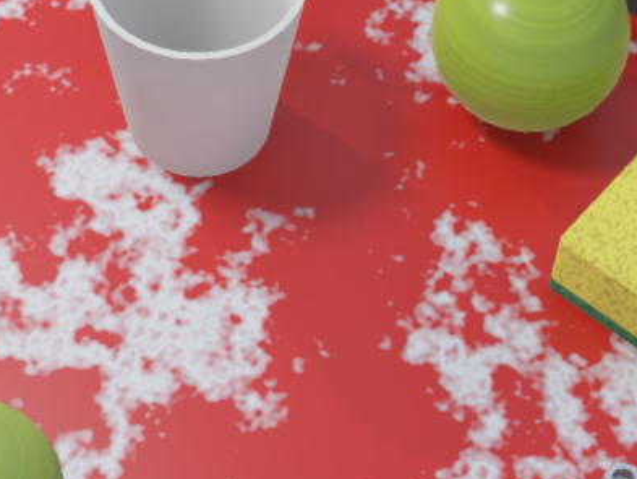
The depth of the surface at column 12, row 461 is 0.657 meters.
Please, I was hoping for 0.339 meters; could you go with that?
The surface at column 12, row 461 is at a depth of 0.657 meters.
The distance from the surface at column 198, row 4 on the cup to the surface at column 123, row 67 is 0.072 meters.
